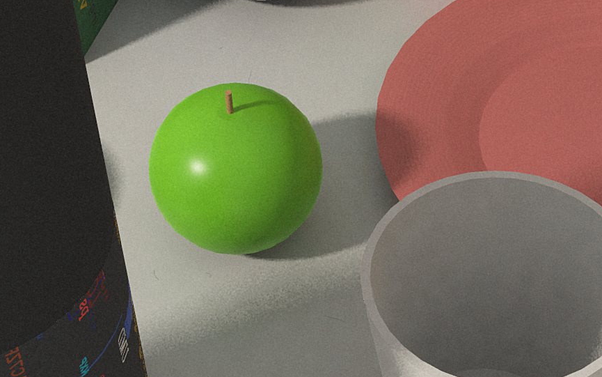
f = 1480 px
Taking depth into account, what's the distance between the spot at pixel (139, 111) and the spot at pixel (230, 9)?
75 mm
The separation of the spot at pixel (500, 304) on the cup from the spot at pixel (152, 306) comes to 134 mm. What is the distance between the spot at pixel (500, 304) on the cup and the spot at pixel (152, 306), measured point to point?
134 mm
